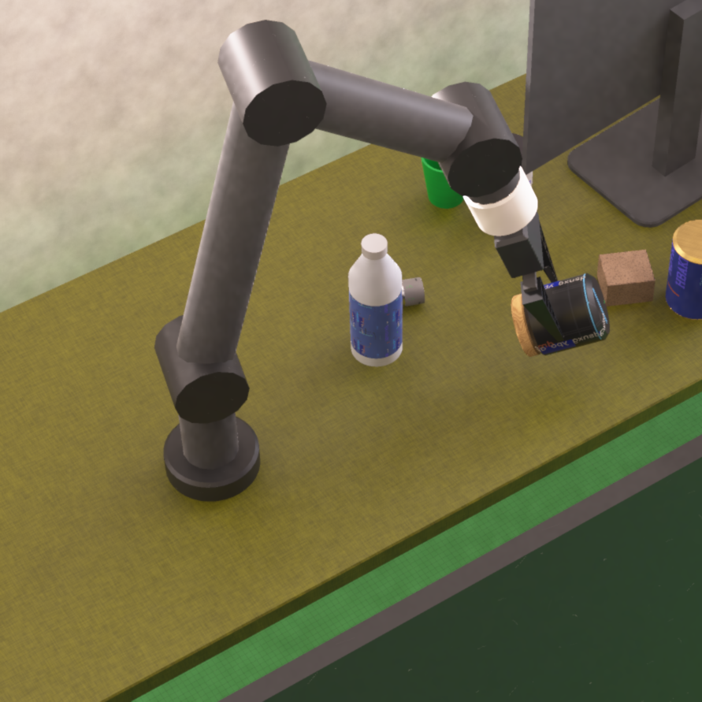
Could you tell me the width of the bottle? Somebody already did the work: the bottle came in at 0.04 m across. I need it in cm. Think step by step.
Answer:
True size = 4.0 cm, as given
So the width is 4.0 cm.
